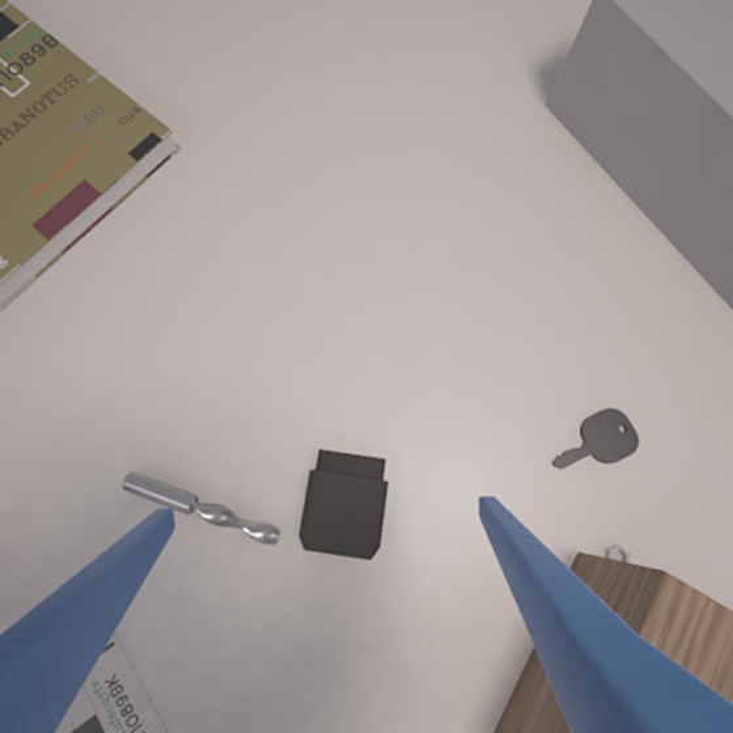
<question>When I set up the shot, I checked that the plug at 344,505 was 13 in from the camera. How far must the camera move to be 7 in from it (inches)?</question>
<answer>6 in</answer>
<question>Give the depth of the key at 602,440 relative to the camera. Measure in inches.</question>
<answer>13.8 in</answer>
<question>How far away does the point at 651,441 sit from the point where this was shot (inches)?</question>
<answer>14 in</answer>
